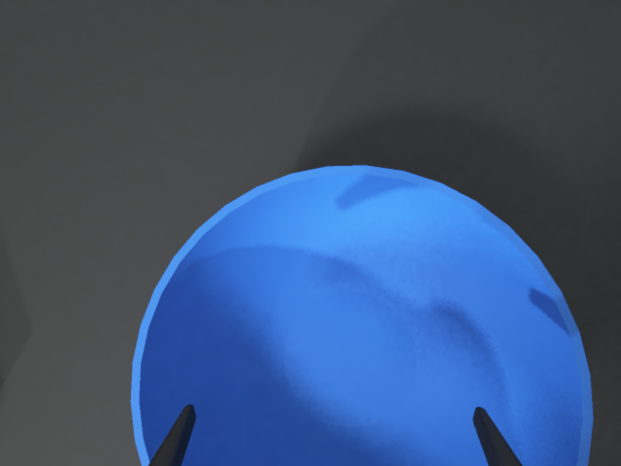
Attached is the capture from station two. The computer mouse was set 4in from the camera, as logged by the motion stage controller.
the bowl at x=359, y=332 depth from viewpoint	7.1in.
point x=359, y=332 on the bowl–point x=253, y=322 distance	1.9in.
